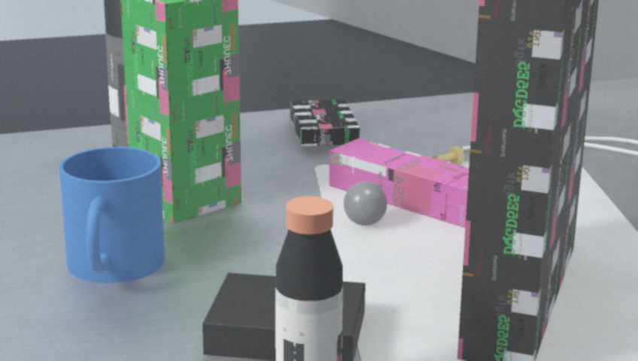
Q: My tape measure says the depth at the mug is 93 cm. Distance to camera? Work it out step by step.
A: Depth ≈ 93.0 cm, as given
No estimate is needed, so the answer is 93.0 cm.
